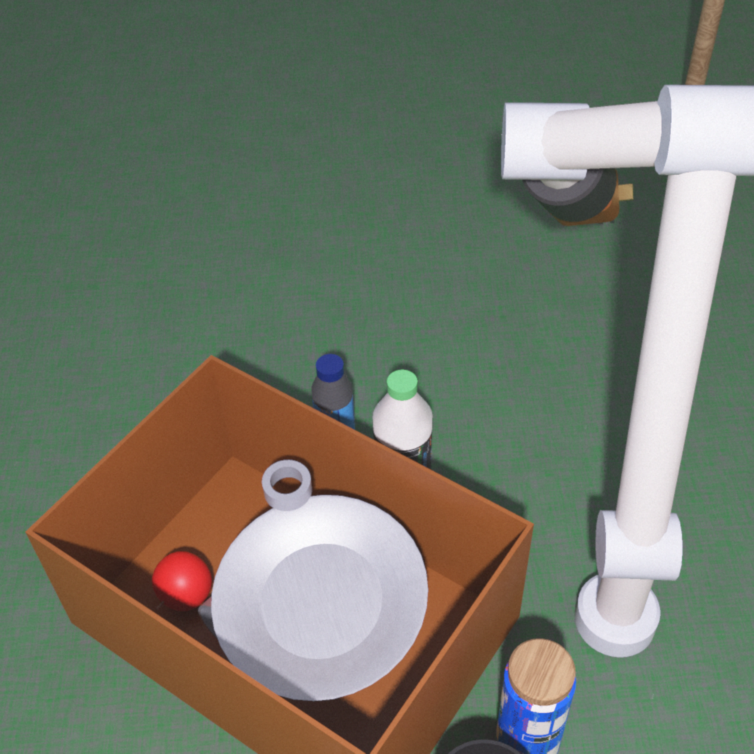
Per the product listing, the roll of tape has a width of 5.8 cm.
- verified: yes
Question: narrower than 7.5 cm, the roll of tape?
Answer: yes

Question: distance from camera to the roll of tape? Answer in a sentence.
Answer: The camera is 126.7 cm from the roll of tape.

